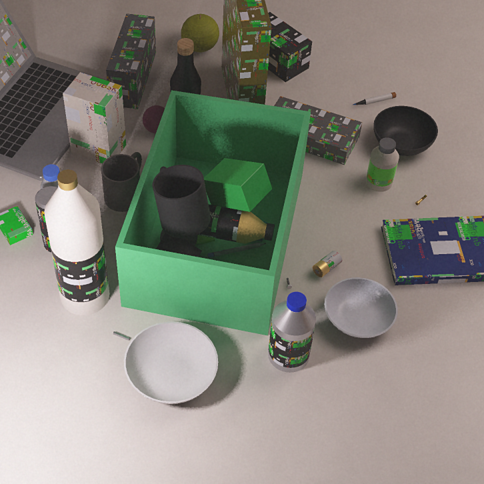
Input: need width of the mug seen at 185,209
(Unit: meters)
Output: 0.08 metres.
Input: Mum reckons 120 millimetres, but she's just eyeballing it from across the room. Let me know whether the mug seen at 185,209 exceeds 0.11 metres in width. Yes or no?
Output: No.
